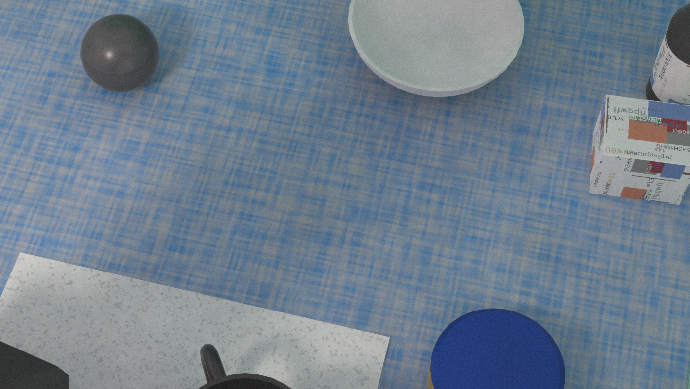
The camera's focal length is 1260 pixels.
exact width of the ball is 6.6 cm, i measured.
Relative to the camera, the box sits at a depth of 101.6 cm.
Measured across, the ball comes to 6.6 cm.
